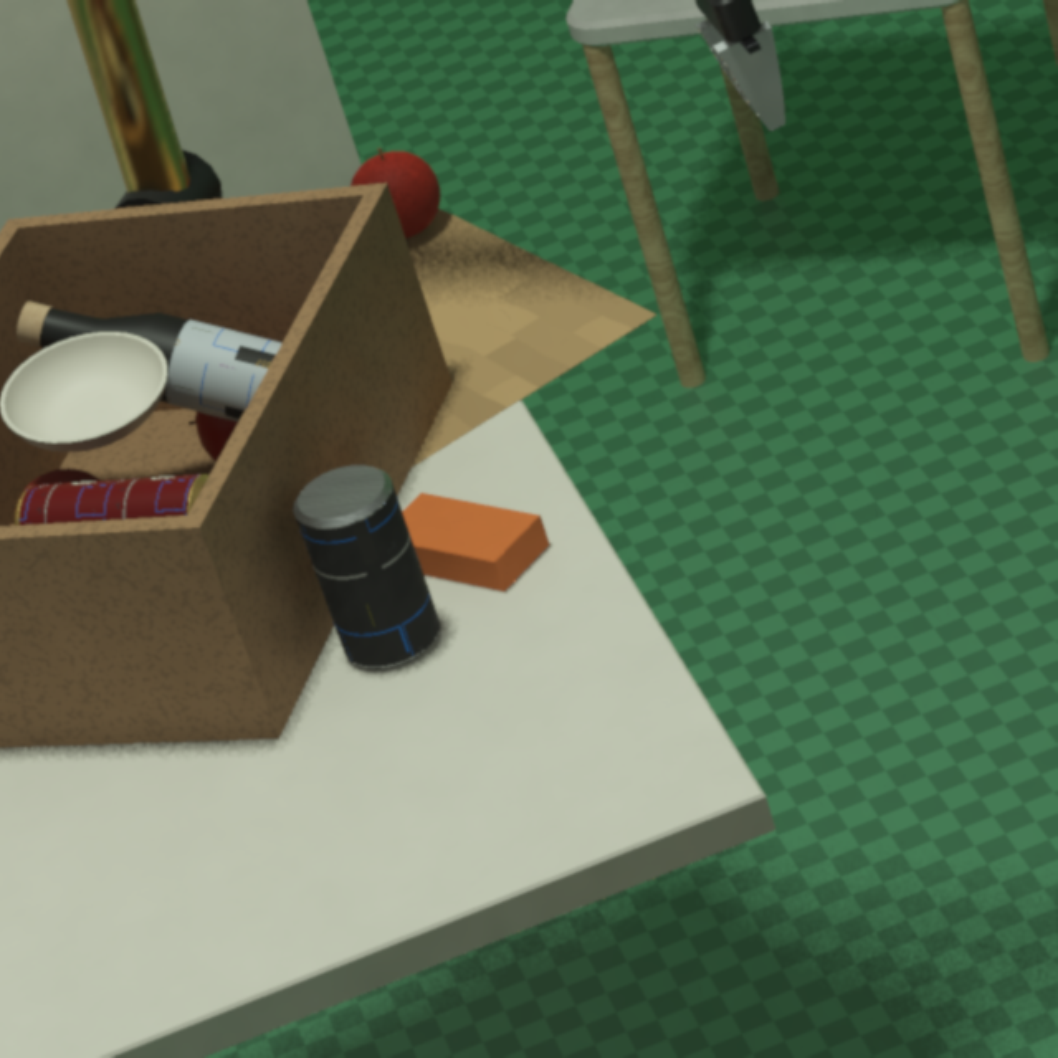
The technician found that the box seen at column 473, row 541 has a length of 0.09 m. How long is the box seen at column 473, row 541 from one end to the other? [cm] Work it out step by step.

Actual size ≈ 9.0 cm (as stated)
There's nothing to calculate: the length is 9.0 cm.
